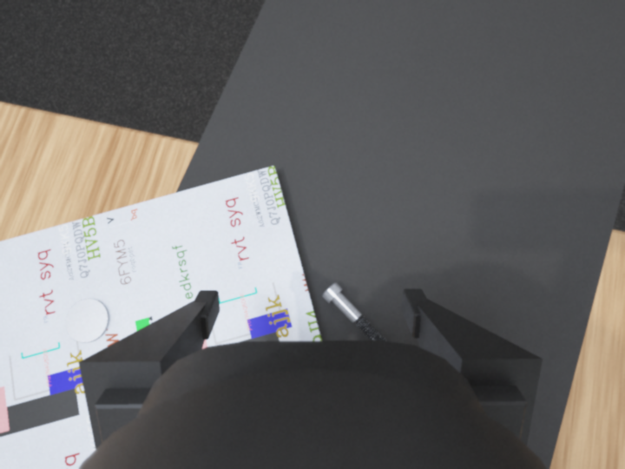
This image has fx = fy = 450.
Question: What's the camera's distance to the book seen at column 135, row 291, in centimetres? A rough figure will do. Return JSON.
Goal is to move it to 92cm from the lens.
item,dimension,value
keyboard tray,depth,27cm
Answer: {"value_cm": 21}

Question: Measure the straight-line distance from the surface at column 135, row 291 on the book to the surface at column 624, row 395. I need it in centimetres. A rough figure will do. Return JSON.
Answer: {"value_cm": 23}

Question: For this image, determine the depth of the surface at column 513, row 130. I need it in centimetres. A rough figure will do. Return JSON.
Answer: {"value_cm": 23}

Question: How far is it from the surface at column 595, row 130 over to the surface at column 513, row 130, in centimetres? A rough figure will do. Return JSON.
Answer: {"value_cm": 4}

